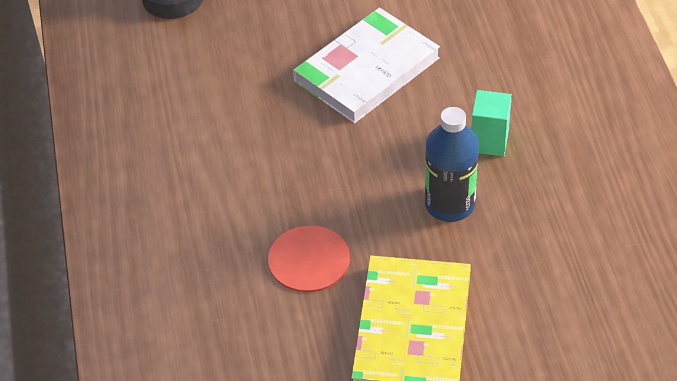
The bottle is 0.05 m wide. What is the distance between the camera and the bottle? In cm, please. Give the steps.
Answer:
Actual size ≈ 5.0 cm (as stated)
Edges: (425, 163), (477, 165)
Size in the image = √((477 − 425)² + (165 − 163)²) = 52 px
Focal length ≈ 1460 px
Distance from the camera = focal length × actual size / size in the image = 1460 × 5.0 / 52 = 140.4 cm
